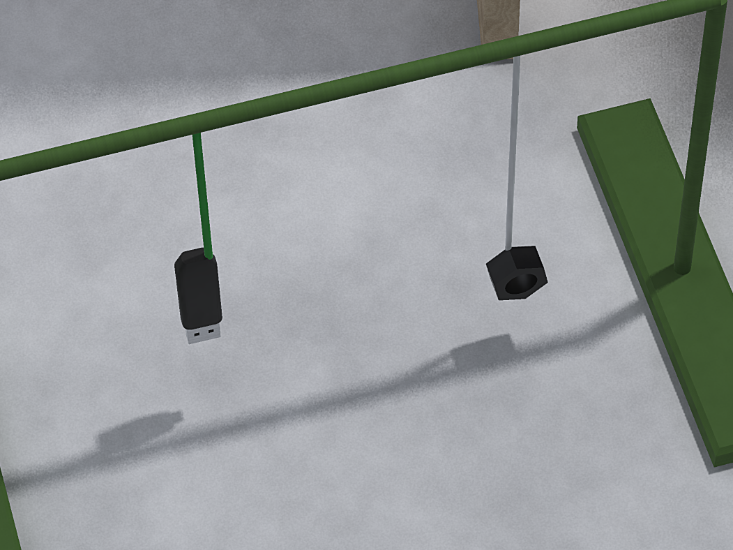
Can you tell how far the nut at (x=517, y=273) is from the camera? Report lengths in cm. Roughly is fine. Roughly 112 cm from the viewpoint.
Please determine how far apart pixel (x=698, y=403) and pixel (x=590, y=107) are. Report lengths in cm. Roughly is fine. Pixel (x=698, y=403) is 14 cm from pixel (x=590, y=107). 14 cm, as you mentioned.
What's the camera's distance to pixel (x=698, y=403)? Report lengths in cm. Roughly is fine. It's 108 cm away.
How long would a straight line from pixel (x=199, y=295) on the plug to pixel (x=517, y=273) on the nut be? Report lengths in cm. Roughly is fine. It comes to 11 cm.
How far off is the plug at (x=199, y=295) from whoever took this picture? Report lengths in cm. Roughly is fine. Depth: 103 cm.
